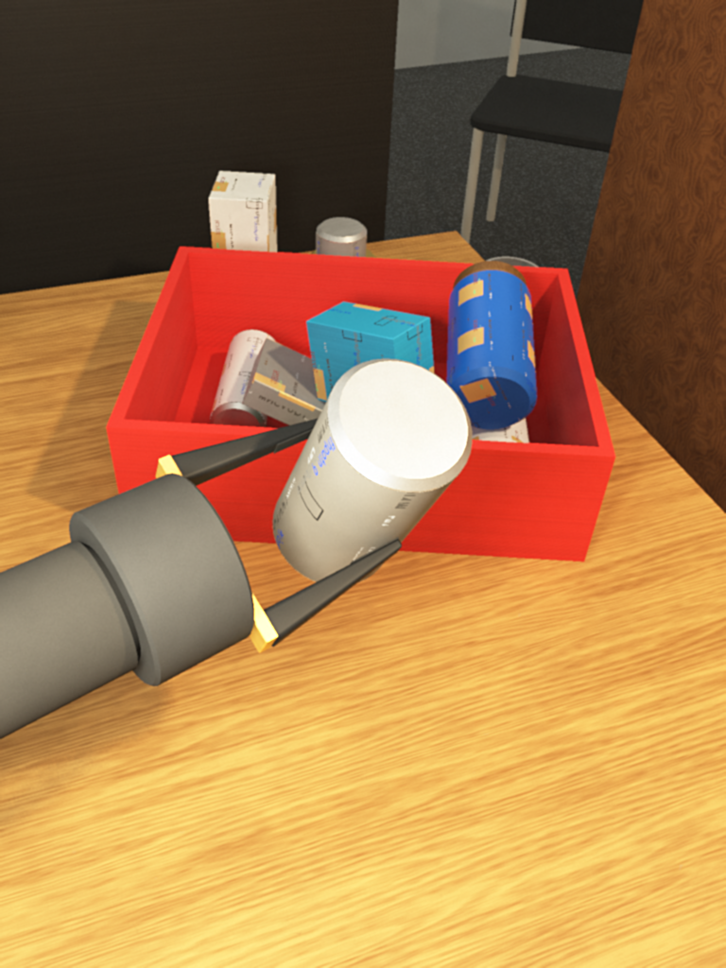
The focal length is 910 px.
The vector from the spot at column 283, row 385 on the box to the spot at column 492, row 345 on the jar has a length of 19.3 cm.
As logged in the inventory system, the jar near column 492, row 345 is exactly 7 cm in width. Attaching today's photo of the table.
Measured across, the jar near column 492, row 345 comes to 7 cm.
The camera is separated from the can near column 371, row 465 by 35.9 cm.
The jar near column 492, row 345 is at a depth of 73.6 cm.
